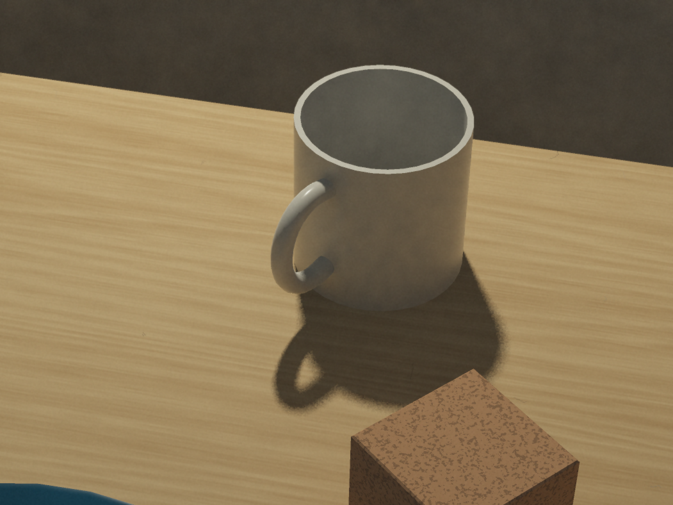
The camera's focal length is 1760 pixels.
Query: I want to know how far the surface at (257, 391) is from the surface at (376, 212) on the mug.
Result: 9.6 centimetres.
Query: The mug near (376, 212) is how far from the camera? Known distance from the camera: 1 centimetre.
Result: That 1 centimetre doesn't fit this picture. I'd estimate 78.5 centimetres.
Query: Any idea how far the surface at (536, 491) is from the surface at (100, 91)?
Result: 40.4 centimetres.
